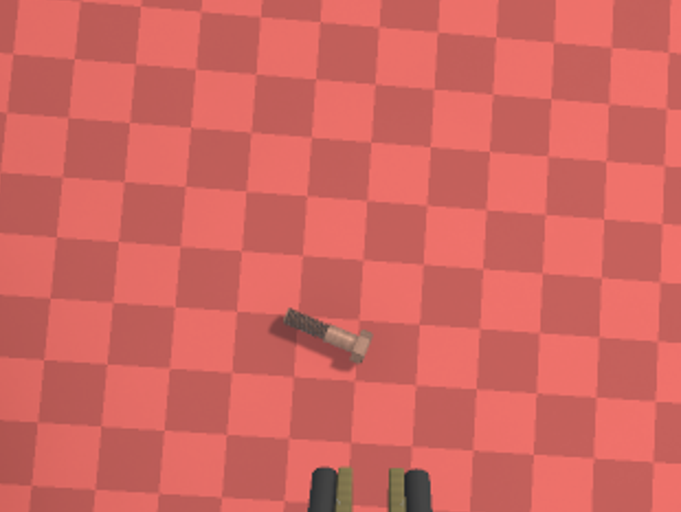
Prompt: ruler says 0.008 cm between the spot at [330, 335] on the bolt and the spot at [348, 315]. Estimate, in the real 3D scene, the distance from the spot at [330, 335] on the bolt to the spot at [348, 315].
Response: I think there's been a mix-up: it looks like 0.008 m, not 0.008 cm.

